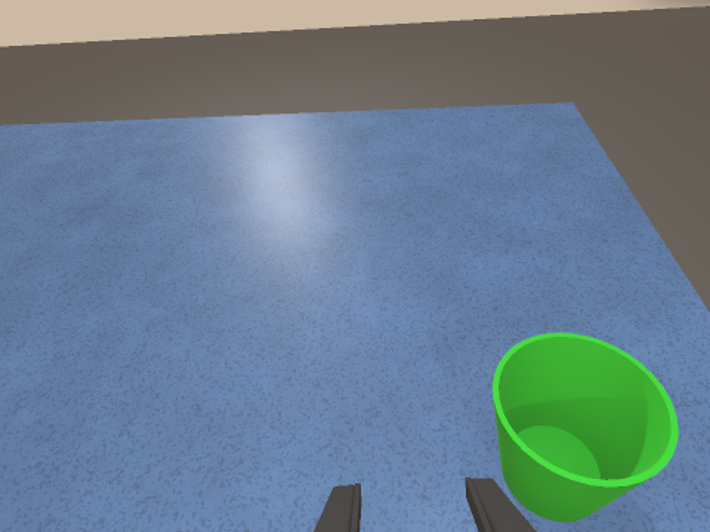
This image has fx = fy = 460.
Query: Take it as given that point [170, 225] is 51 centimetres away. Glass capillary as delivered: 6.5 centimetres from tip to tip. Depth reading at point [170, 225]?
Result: 51 centimetres.
